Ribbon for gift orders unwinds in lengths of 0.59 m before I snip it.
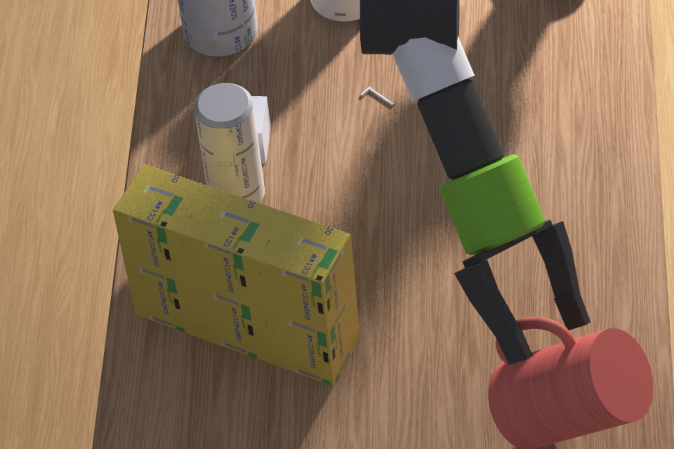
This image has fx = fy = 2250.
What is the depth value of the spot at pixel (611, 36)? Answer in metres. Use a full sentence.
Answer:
The spot at pixel (611, 36) has a depth from the camera of 2.2 m.
